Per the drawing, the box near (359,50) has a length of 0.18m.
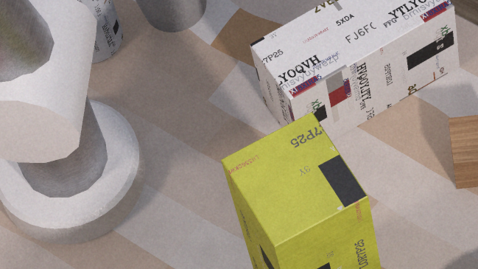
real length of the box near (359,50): 0.18m
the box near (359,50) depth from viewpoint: 1.55m
